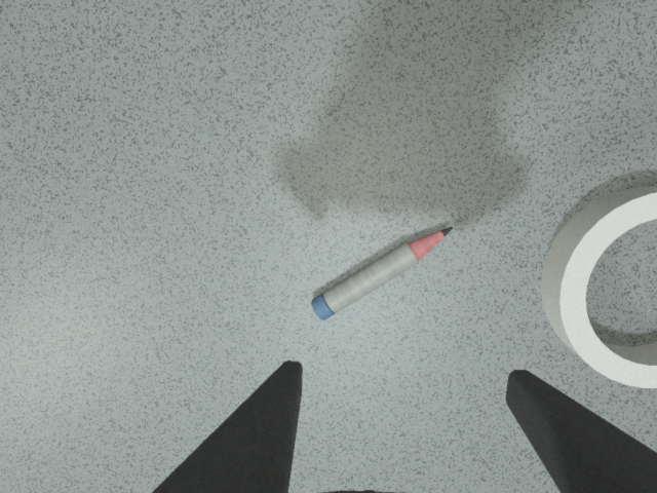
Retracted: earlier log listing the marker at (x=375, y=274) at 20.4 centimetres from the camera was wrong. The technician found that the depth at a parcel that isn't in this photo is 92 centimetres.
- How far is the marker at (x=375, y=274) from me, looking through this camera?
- 24.2 centimetres.
